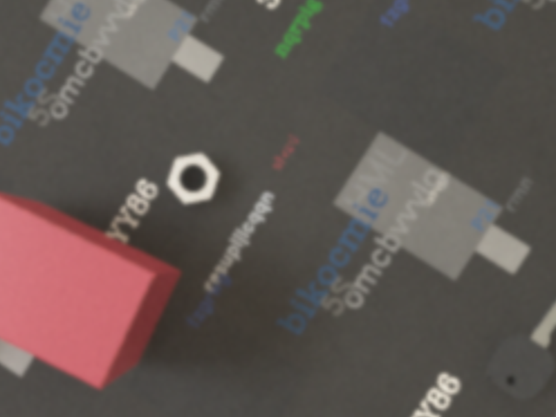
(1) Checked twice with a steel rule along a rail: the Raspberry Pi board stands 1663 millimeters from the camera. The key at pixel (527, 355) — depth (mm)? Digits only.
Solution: 345
